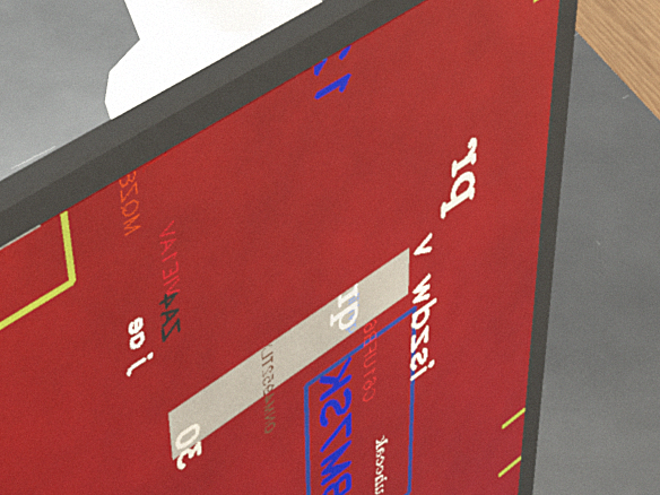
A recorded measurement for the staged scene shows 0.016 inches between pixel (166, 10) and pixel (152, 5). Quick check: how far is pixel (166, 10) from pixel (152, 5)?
Roughly 0.3 inches. The 0.016 inches figure must have the wrong number or unit.
